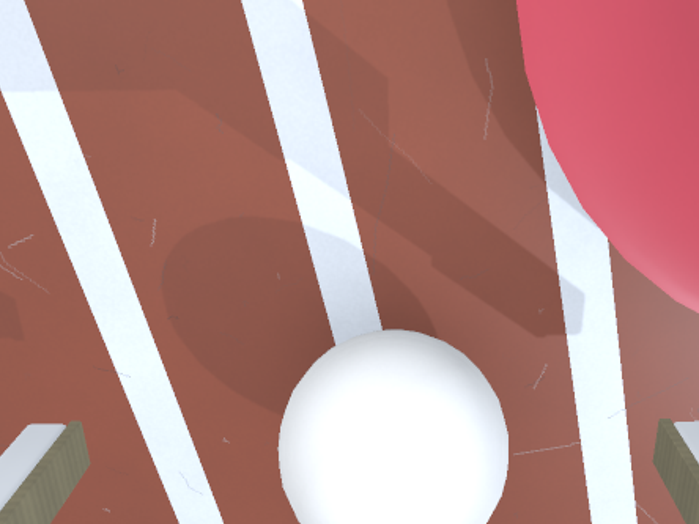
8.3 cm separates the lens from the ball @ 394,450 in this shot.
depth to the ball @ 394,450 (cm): 8.3
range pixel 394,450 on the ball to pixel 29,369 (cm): 7.4
